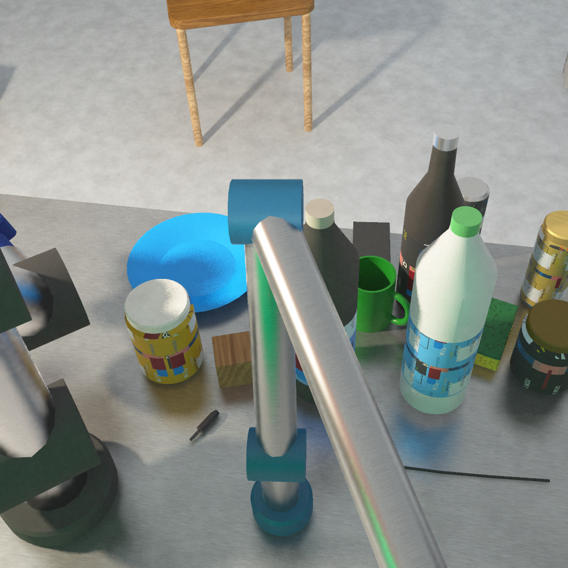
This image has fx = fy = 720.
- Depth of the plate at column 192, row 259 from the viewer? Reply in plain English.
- The plate at column 192, row 259 sits 113.1cm from the camera.
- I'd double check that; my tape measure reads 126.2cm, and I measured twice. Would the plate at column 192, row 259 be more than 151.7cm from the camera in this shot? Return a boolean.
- False
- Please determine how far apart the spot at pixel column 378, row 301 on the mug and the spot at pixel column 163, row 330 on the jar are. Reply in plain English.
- The distance from the spot at pixel column 378, row 301 on the mug to the spot at pixel column 163, row 330 on the jar is 32.5cm.
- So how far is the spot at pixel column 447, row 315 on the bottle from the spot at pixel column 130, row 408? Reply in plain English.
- As the crow flies, the spot at pixel column 447, row 315 on the bottle to the spot at pixel column 130, row 408 is 49.3cm.
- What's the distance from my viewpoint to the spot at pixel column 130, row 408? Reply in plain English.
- The camera is separated from the spot at pixel column 130, row 408 by 107.1cm.
